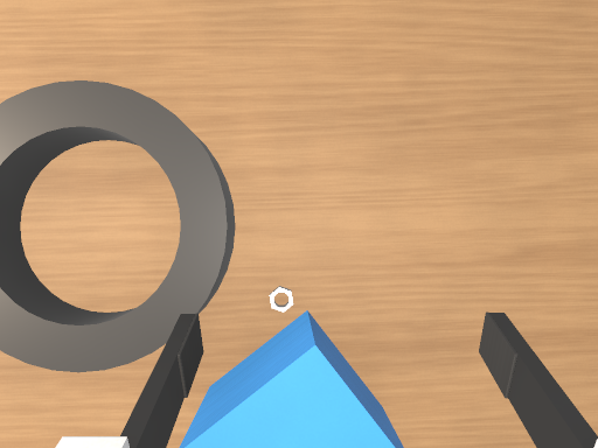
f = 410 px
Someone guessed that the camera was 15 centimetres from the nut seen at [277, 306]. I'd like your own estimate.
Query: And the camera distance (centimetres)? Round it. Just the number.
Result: 18
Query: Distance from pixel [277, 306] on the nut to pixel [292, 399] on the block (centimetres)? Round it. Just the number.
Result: 5
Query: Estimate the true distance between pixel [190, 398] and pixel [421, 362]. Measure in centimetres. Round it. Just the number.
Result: 10
